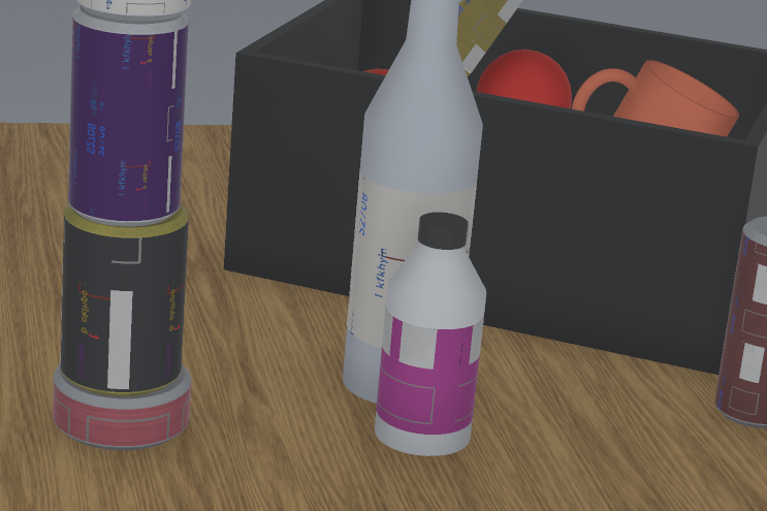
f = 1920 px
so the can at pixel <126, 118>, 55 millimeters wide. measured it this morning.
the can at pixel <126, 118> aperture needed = 55 millimeters
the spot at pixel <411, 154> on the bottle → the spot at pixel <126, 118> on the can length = 164 millimeters
